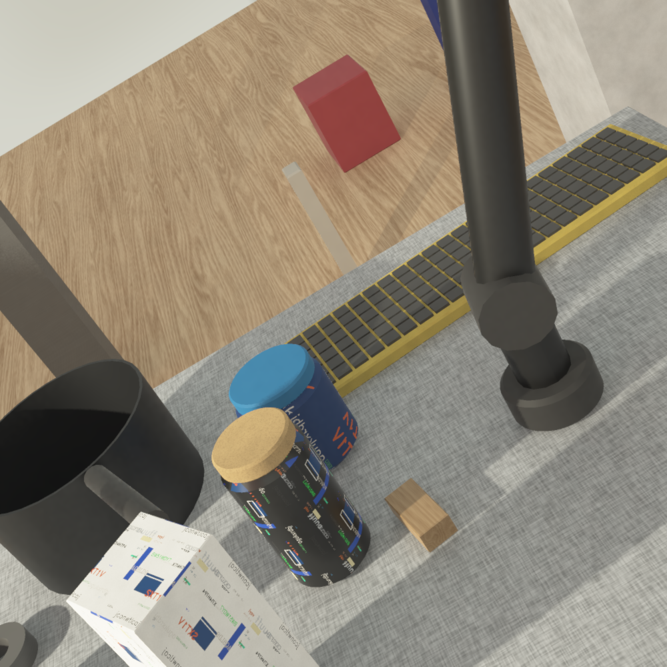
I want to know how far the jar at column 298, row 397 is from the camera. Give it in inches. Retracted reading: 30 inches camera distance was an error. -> about 34.4 inches
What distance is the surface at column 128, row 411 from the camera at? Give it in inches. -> about 41.9 inches
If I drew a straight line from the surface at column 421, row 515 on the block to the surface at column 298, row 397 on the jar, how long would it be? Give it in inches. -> about 6.1 inches
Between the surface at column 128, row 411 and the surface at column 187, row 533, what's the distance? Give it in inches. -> about 18.2 inches
